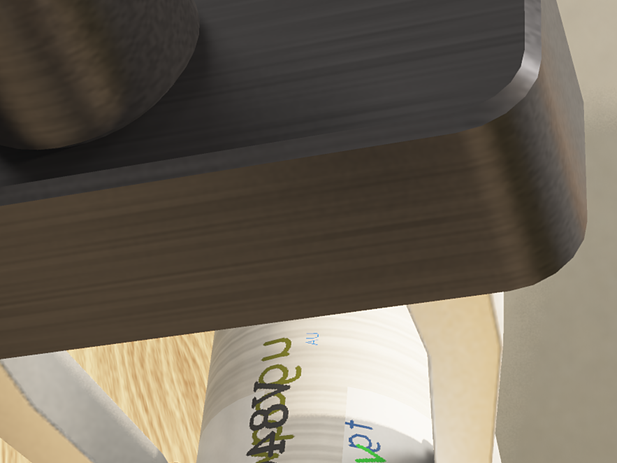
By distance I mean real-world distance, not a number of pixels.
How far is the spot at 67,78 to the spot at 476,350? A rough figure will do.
About 10 centimetres, straight-line.

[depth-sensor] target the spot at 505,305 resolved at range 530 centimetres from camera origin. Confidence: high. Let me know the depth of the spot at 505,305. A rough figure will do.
Depth: 530 centimetres.

